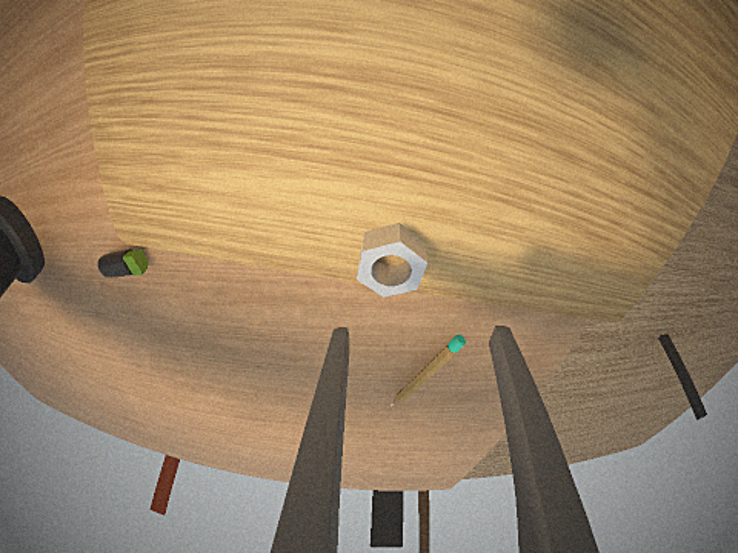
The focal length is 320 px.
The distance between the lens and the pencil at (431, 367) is 23.4 cm.
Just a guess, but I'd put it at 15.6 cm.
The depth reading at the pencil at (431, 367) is 23.4 cm.
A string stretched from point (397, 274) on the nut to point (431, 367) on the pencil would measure 9.8 cm.
